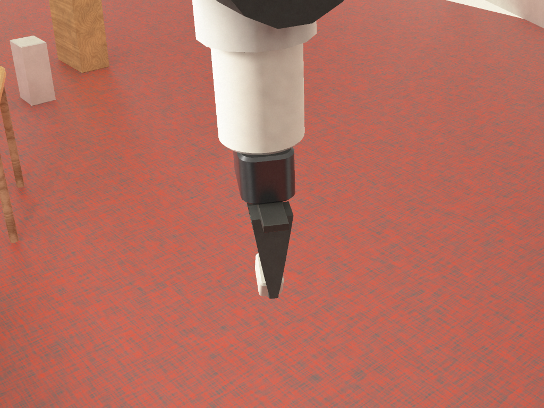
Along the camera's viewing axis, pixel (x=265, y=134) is 465 mm out.
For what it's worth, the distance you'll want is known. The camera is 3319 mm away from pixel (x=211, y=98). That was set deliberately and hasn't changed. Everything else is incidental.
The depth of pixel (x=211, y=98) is 3319 mm.
